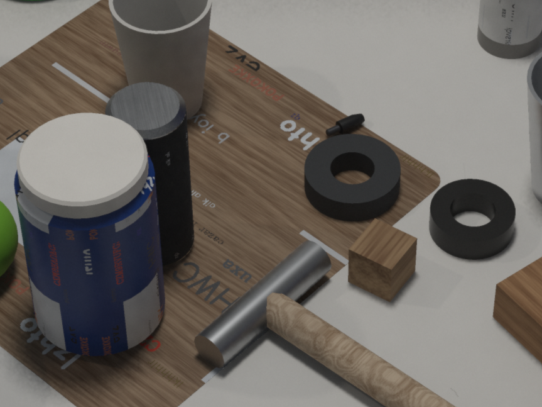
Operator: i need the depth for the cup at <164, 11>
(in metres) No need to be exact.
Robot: 1.4 metres
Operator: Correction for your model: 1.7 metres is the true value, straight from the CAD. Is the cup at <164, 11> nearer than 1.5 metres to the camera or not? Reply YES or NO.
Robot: NO
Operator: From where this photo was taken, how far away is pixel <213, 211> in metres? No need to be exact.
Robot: 1.6 metres
